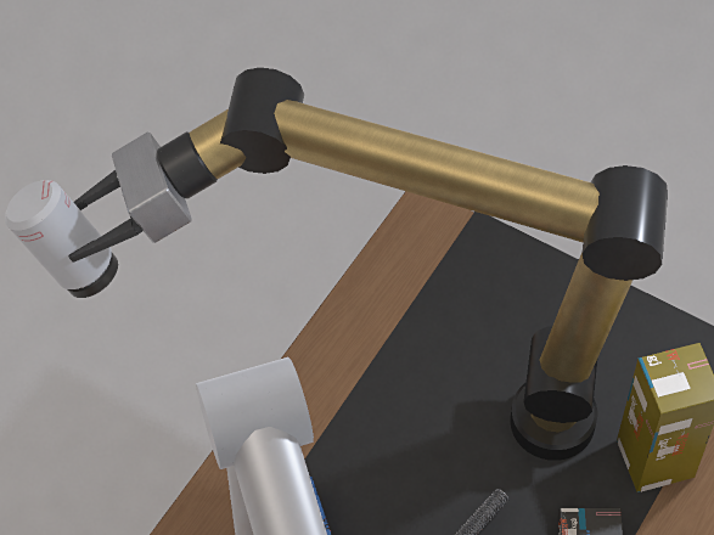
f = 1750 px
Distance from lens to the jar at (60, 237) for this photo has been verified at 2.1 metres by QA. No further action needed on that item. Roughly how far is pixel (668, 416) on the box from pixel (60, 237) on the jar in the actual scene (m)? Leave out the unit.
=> 0.77
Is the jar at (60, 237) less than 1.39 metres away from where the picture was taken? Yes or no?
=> No.
